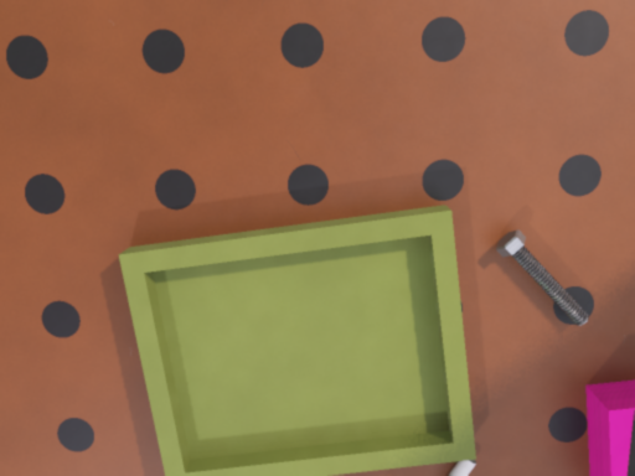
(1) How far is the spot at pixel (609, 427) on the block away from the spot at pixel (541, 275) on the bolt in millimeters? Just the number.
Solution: 58
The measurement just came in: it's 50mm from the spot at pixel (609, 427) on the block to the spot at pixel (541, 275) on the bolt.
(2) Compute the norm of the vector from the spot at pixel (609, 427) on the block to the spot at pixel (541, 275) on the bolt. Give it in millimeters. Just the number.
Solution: 50
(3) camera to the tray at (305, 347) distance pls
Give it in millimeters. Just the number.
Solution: 203
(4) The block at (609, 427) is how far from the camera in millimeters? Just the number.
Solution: 189
